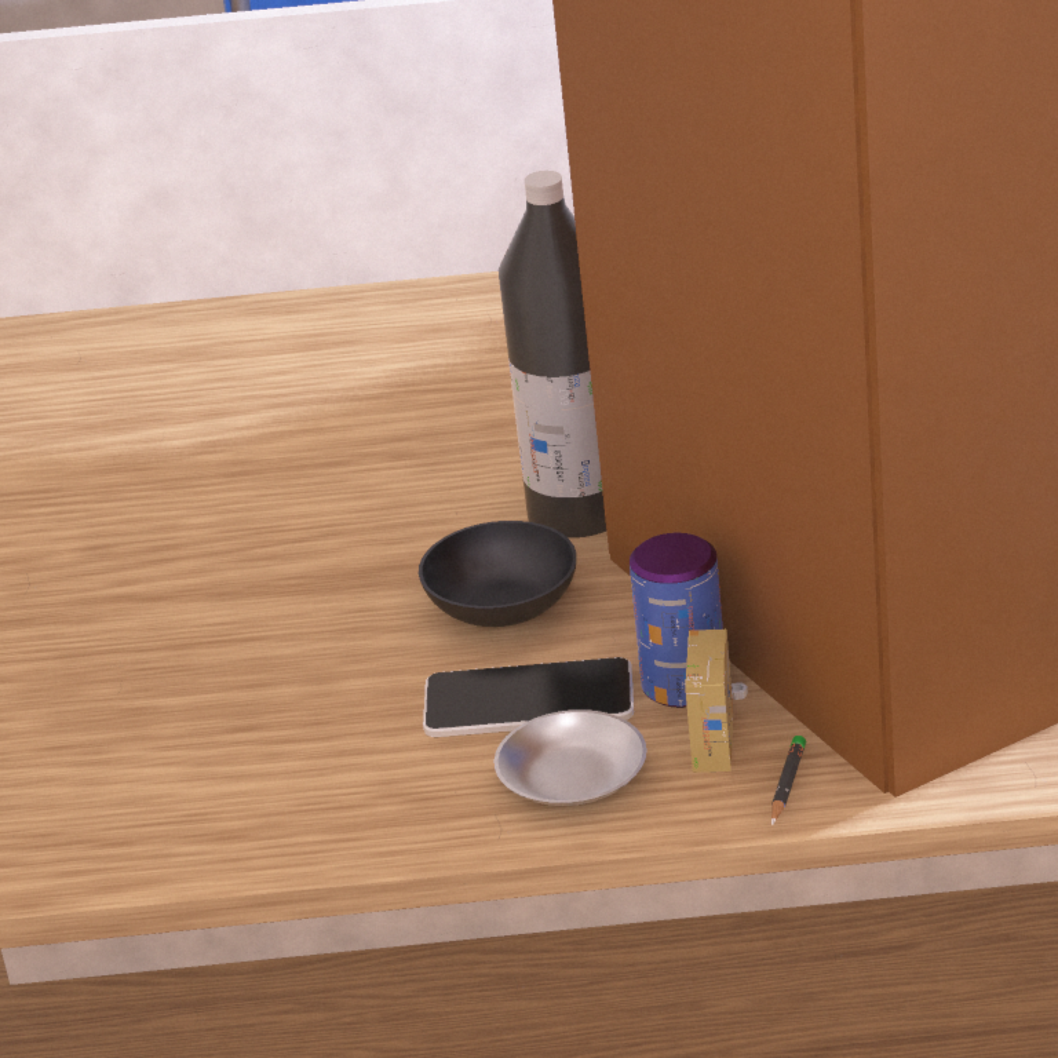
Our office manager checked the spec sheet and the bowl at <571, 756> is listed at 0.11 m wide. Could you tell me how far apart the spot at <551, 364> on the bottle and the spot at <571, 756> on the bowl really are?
0.34 m
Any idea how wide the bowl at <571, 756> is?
0.11 m
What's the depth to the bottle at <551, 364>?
2.31 m
